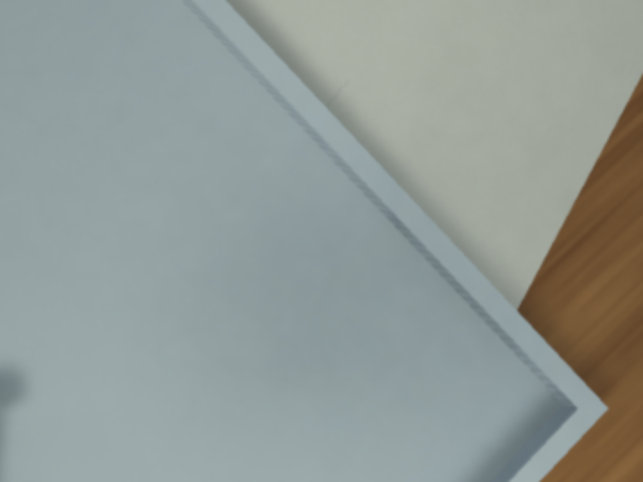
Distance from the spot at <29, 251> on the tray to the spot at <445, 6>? 122 mm
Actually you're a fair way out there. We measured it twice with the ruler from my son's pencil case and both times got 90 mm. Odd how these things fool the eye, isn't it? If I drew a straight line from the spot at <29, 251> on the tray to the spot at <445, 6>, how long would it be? 90 mm
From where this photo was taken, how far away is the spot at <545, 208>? 182 mm
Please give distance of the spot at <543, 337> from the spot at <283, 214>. 56 mm
